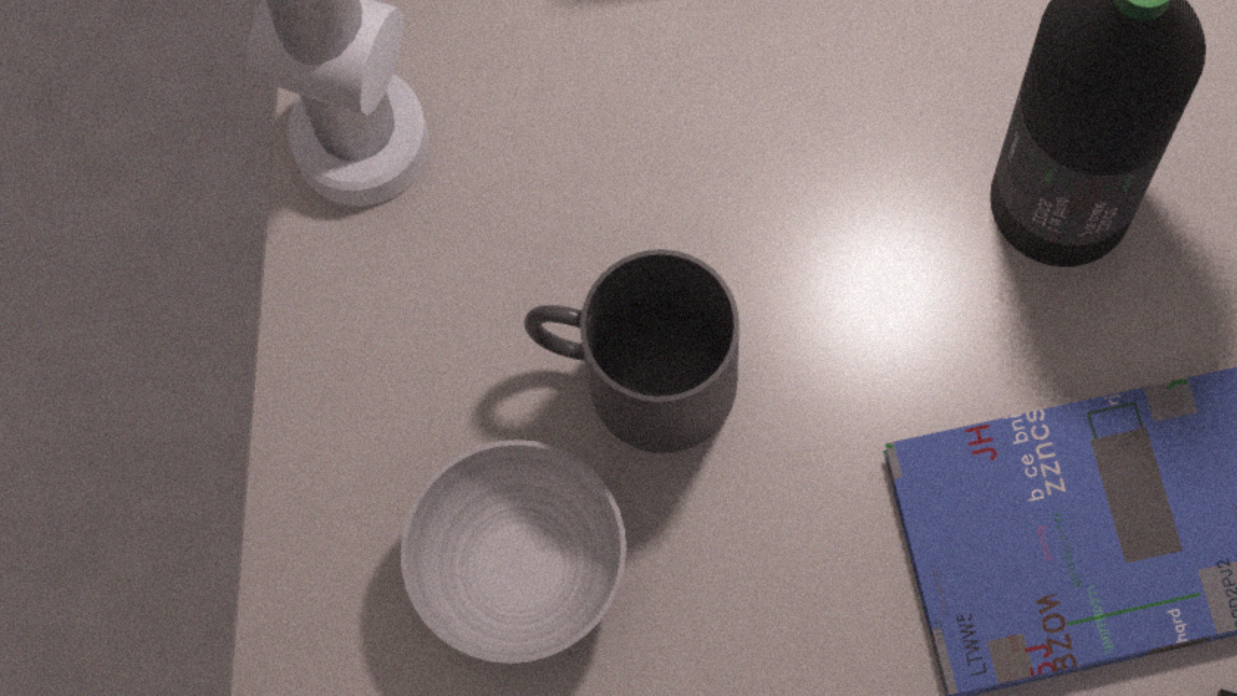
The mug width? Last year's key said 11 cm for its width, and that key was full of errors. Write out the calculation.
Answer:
Depth ≈ 136.5 cm
Opposite edges: (591, 398), (726, 283)
Span in pixels = sqrt((726 - 591)^2 + (398 - 283)^2) = 177 px
Focal length ≈ 2420 px
Physical span = depth * span in pixels / focal length = 136.5 * 177 / 2420 = 10.0 cm
